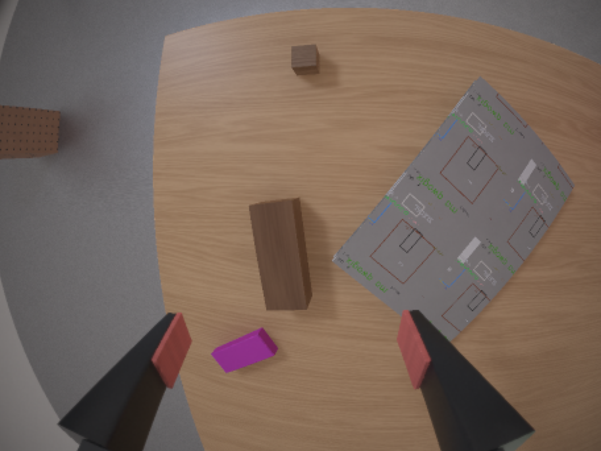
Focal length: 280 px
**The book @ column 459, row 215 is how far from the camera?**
roughly 21.1 centimetres

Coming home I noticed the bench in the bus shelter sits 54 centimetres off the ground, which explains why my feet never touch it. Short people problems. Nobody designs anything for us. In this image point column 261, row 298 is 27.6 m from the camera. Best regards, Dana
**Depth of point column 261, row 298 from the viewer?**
It looks closer to 27.6 centimetres, so I'd double-check that 27.6 m.

